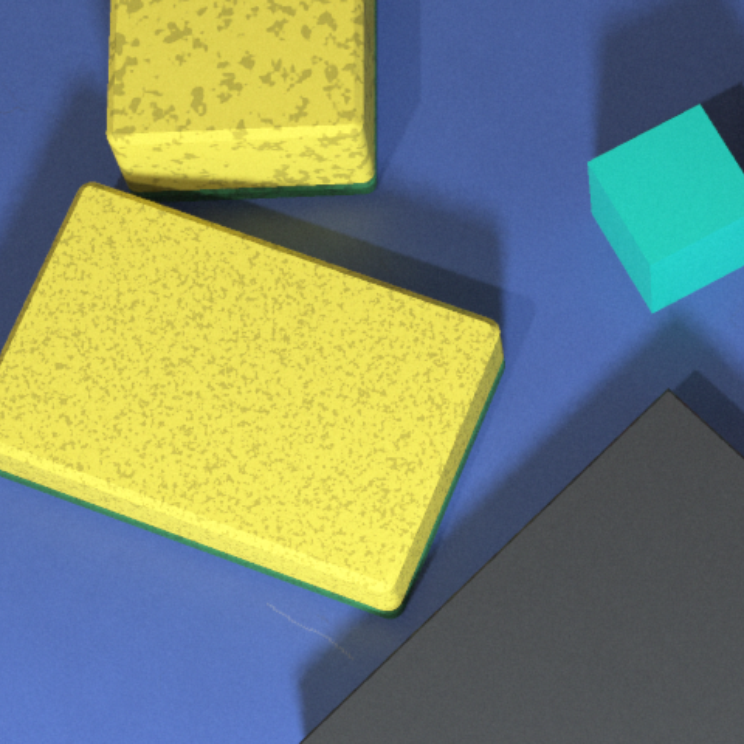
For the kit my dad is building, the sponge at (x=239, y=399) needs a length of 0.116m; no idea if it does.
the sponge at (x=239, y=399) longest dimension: 0.112m
